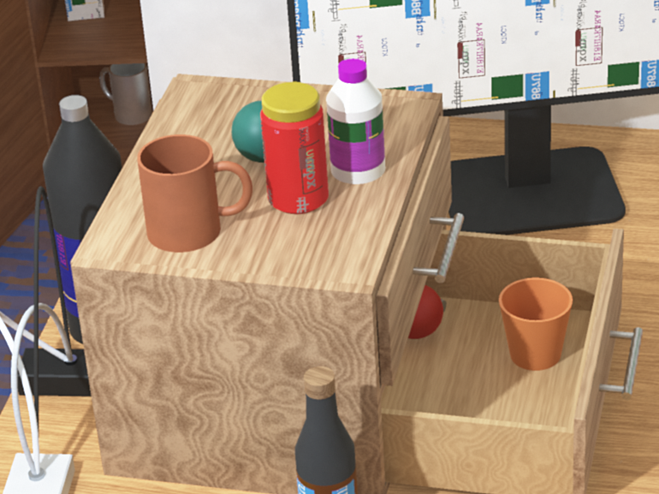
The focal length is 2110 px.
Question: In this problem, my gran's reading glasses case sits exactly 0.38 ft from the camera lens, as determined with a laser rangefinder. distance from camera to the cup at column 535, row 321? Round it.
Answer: It's roughly 8 ft from the lens.

